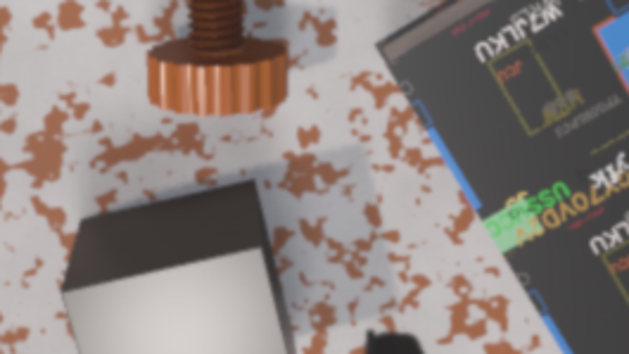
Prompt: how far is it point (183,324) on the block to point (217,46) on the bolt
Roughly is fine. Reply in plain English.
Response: From point (183,324) on the block to point (217,46) on the bolt it is 7 centimeters.

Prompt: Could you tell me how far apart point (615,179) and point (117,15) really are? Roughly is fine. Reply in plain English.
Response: Going straight from point (615,179) to point (117,15) covers 14 centimeters.

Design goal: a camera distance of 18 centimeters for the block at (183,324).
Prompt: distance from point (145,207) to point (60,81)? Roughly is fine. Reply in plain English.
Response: The 3D distance between point (145,207) and point (60,81) comes to 4 centimeters.

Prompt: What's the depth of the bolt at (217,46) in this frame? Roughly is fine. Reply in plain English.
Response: The depth of the bolt at (217,46) is 33 centimeters.

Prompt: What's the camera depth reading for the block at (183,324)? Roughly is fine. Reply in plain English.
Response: Measured from the camera, the block at (183,324) is 32 centimeters away.

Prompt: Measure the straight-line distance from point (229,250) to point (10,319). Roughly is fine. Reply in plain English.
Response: The straight-line distance between point (229,250) and point (10,319) is 9 centimeters.

